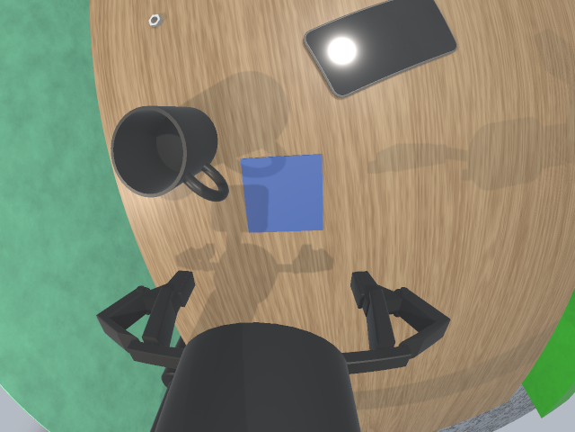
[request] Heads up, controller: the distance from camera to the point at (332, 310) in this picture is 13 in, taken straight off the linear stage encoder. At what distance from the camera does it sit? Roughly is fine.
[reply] 13 in
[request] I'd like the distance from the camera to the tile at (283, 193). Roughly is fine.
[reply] 11 in
